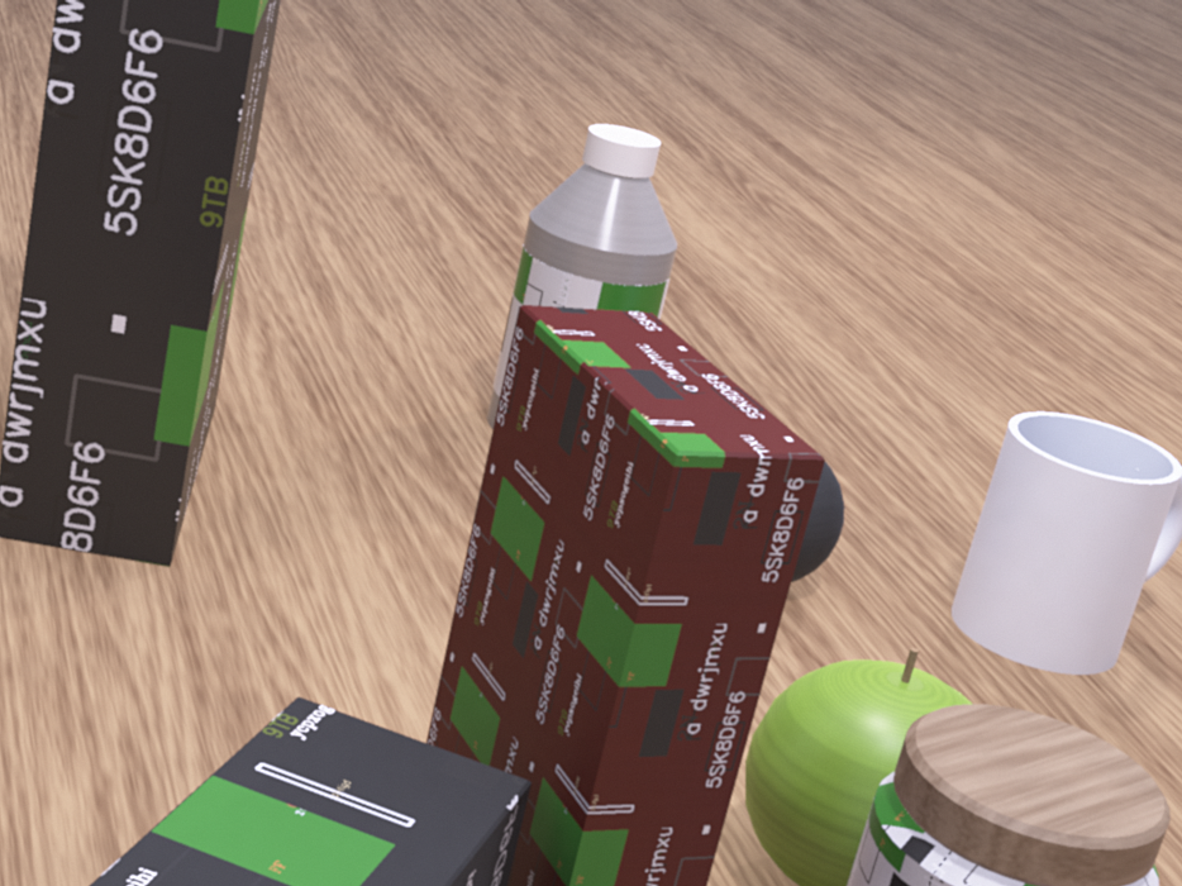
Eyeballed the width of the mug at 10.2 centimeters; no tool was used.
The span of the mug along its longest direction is 10.1 centimeters.
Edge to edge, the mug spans 6.8 centimeters.
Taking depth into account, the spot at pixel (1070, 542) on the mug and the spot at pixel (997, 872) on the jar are 31.9 centimeters apart.
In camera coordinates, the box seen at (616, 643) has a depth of 50.2 centimeters.
